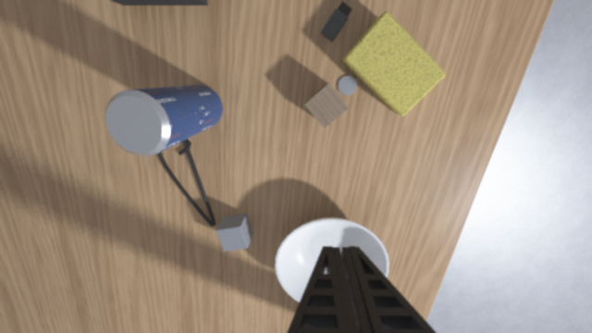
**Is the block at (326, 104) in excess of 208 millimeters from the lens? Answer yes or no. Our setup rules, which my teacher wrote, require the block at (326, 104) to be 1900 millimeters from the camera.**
yes

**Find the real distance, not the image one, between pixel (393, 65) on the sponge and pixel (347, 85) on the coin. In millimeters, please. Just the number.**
57

